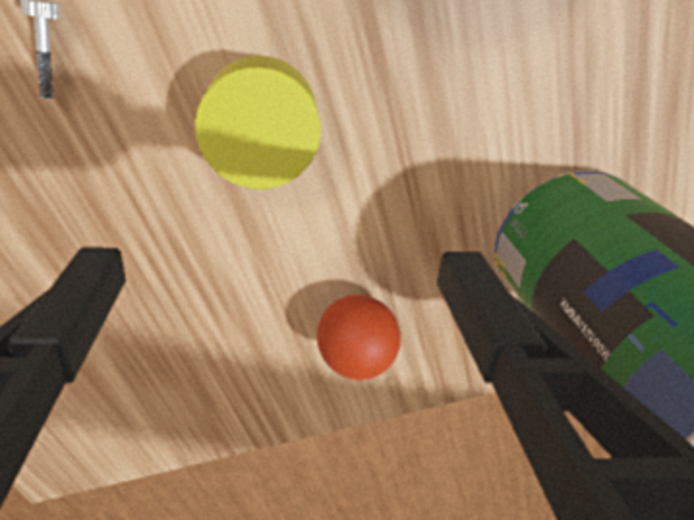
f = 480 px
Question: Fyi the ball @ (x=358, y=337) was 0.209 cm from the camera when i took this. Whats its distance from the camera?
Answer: About 0.209 meters, going by the photo. Is 0.209 cm a typo?

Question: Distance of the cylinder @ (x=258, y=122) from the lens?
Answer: The depth is 0.164 meters.

